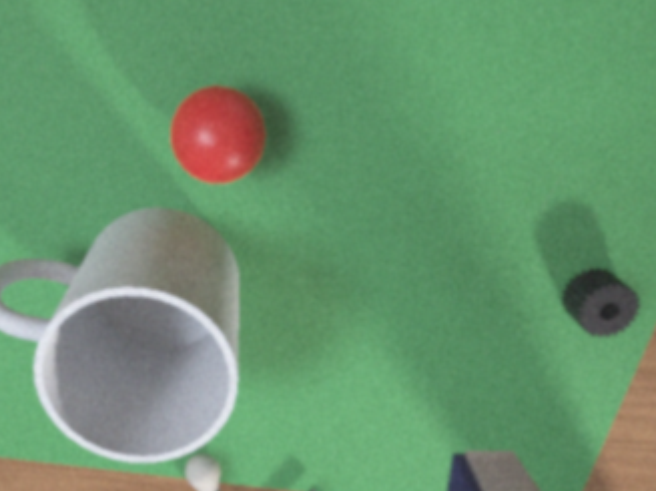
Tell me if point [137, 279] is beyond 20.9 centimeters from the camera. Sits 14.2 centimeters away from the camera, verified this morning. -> no
